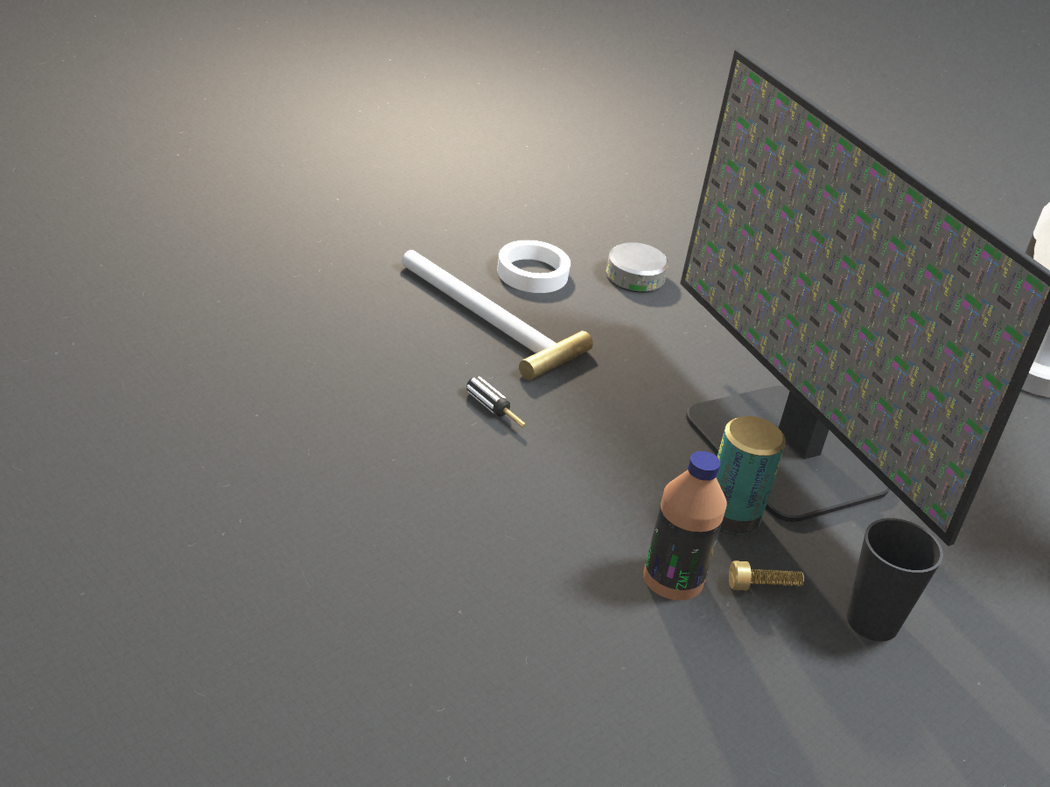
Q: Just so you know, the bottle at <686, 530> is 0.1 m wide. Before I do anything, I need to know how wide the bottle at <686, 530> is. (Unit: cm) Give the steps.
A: Physical size = 10.0 cm, as given
No estimate is needed, so the answer is 10.0 cm.
